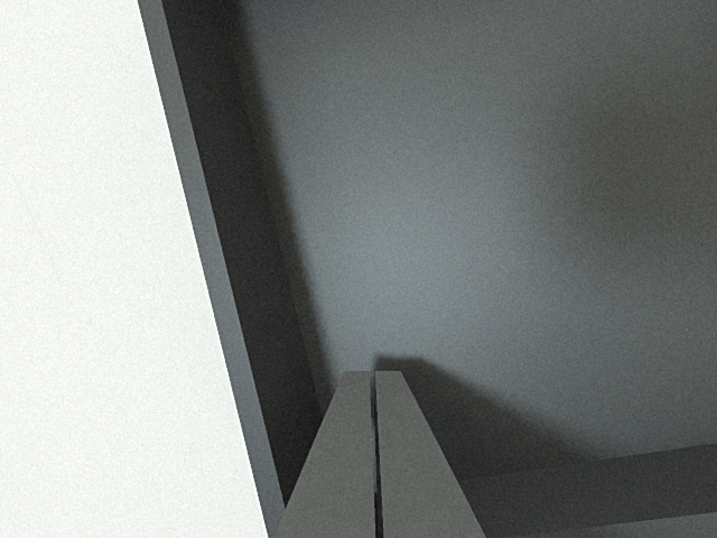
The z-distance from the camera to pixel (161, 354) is 140 mm.
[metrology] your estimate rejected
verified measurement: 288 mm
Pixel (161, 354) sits 288 mm from the camera.
